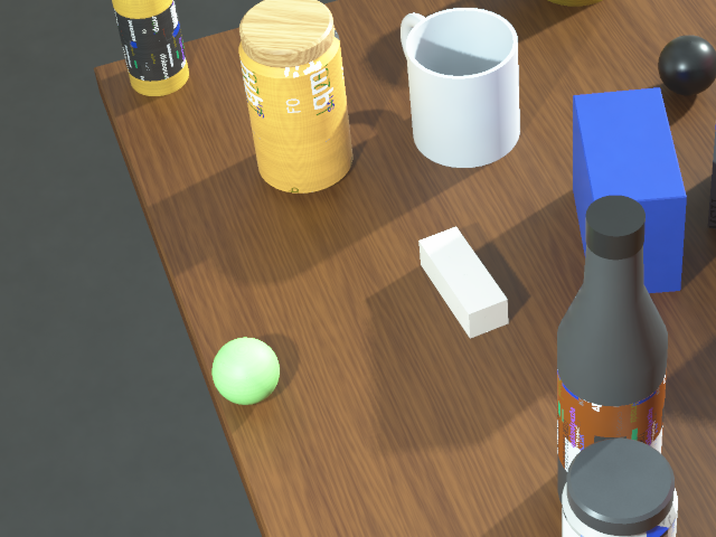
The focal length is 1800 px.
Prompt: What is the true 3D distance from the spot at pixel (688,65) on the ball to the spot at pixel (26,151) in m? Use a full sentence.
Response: The direct distance between the spot at pixel (688,65) on the ball and the spot at pixel (26,151) works out to 1.205 meters.

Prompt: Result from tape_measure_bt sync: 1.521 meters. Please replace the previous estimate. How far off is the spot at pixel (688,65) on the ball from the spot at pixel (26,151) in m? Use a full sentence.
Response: Measured point to point, the spot at pixel (688,65) on the ball and the spot at pixel (26,151) are 1.521 meters apart.

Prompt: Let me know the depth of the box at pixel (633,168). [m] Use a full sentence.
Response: In camera coordinates, the box at pixel (633,168) has a depth of 1.449 meters.

